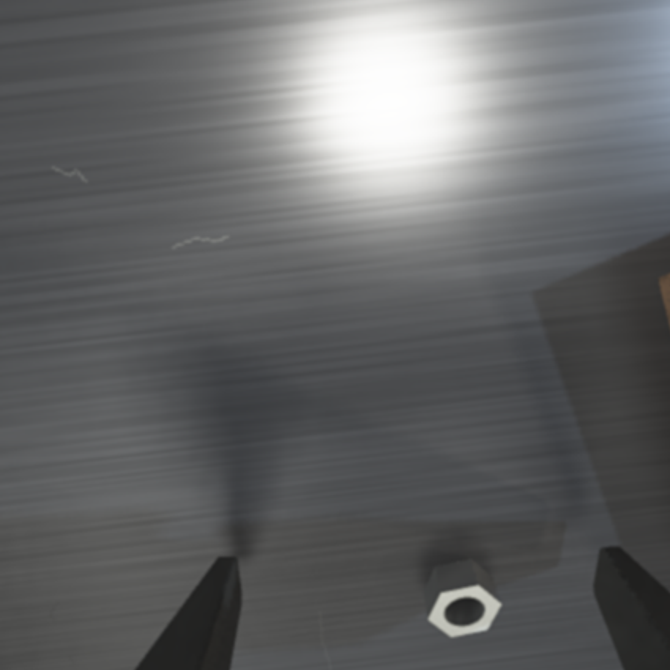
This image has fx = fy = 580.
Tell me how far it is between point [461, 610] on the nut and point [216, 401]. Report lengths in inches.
2.7 inches

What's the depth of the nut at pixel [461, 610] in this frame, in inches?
4.8 inches

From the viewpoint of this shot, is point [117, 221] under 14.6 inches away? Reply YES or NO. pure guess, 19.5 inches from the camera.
YES

